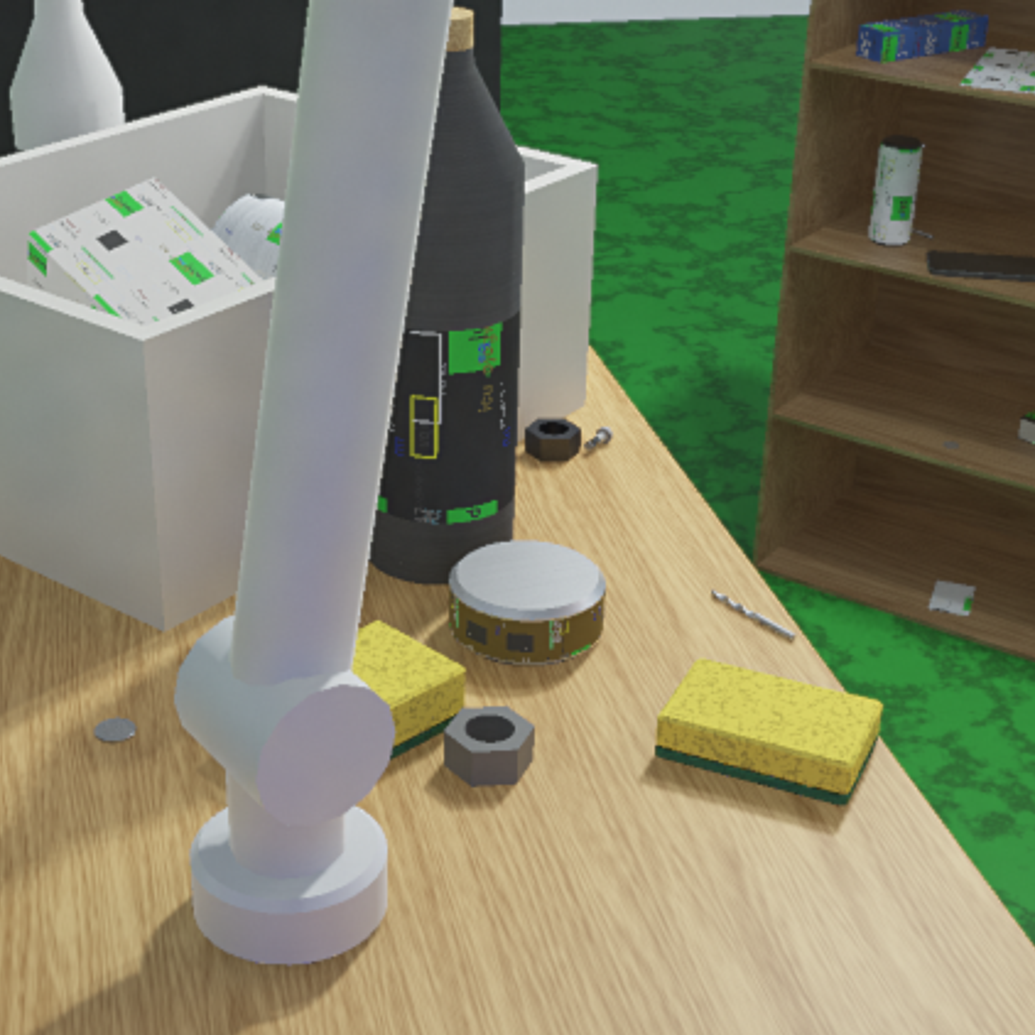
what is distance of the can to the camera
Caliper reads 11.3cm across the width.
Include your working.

Physical span ≈ 11.3 cm (as stated)
Endpoints: (450, 603), (604, 603)
Apparent span = 604 − 450 = 154 px
Focal length ≈ 1850 px
Distance from the camera = focal length × physical span / apparent span = 1850 × 11.3 / 154 = 135.7 cm
